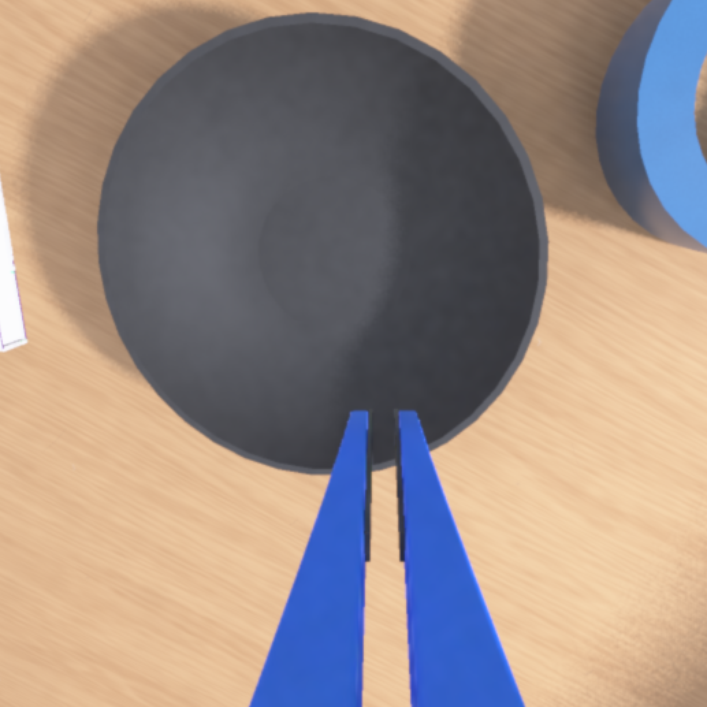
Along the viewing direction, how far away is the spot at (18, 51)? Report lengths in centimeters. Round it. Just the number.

24

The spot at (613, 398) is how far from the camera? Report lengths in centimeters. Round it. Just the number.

25

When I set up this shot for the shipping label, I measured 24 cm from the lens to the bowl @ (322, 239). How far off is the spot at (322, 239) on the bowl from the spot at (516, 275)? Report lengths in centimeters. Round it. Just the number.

9

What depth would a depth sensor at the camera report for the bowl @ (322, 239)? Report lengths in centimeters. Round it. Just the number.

24

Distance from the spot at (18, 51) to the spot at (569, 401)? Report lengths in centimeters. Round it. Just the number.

29

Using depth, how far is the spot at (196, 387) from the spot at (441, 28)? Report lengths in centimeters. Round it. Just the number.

18

